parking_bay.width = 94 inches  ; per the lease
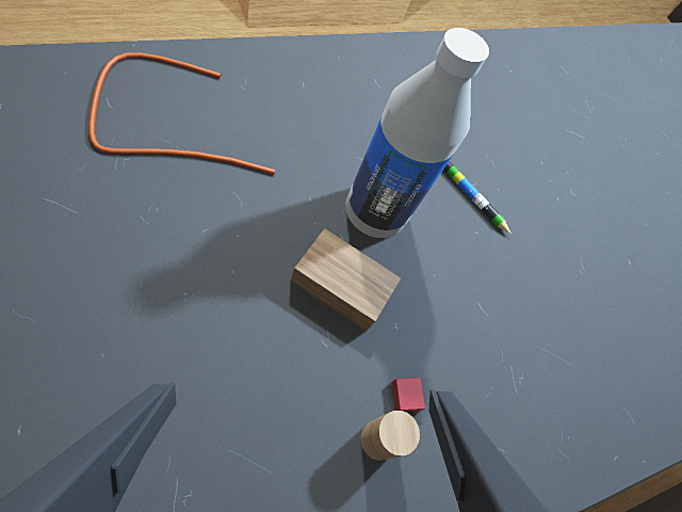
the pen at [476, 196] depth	19.1 inches
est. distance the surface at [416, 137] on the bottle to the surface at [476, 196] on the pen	7.2 inches
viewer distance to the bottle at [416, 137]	12.8 inches
